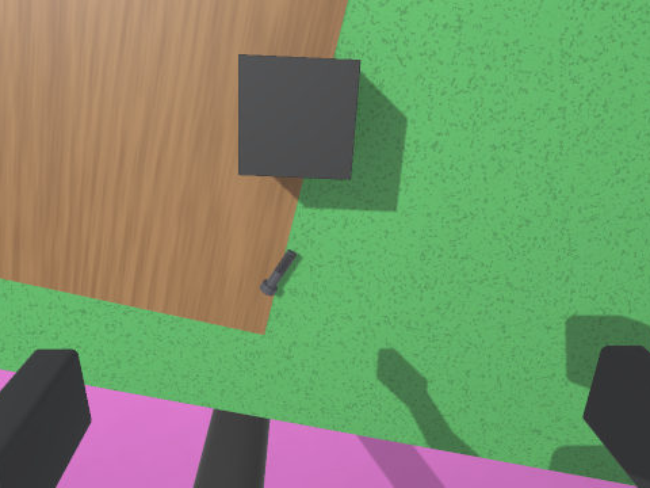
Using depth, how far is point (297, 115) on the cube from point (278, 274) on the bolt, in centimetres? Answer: 9.7 cm.
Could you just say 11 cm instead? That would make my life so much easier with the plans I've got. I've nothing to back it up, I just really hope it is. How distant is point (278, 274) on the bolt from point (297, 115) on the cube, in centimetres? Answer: 9.7 cm.
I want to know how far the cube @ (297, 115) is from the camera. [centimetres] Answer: 19.3 cm.
